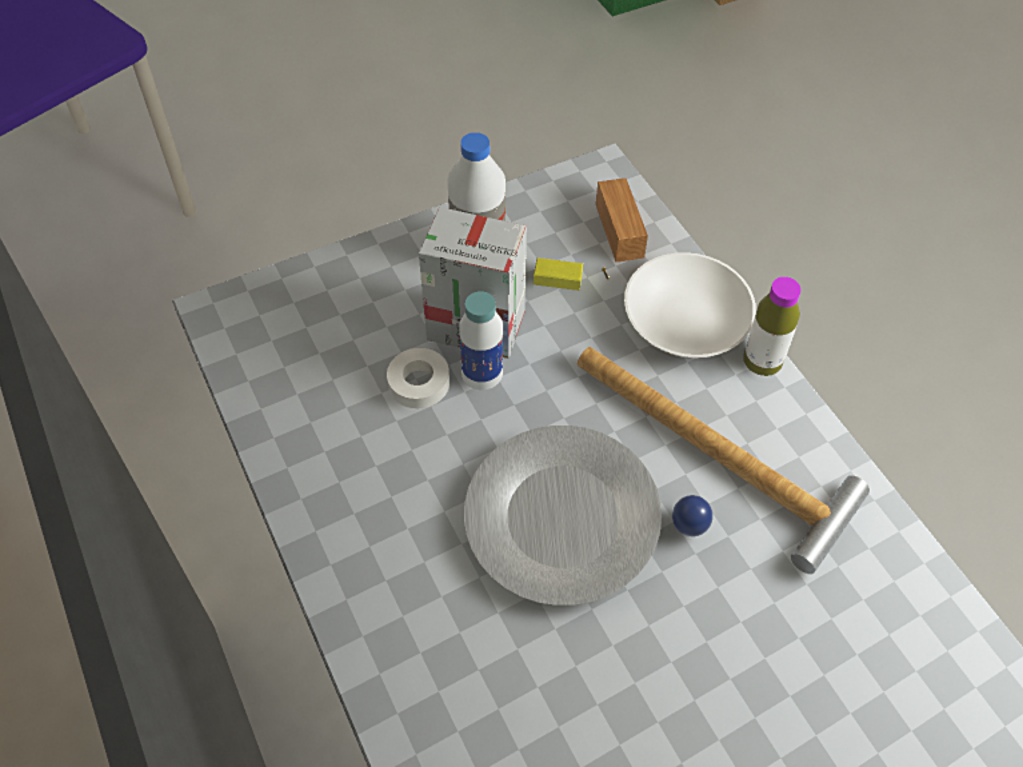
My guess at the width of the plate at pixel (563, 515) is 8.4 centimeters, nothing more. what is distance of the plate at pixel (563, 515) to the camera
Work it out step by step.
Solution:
Actual span ≈ 19.0 cm
Endpoints: (464, 515), (660, 515)
Apparent span = 660 - 464 = 196 px
Focal length ≈ 1070 px
Distance = focal length × actual span / apparent span = 1070 × 19.0 / 196 = 103.7 cm
